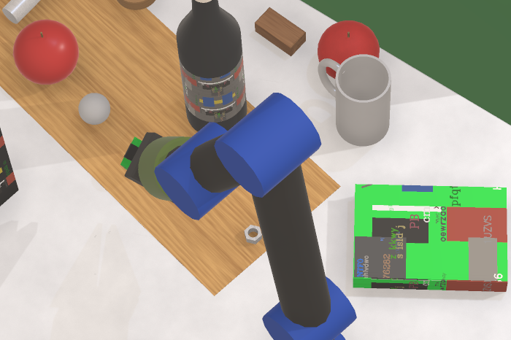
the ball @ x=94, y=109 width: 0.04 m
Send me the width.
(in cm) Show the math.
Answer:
True size = 4.0 cm (your figure)
So the width is 4.0 cm.
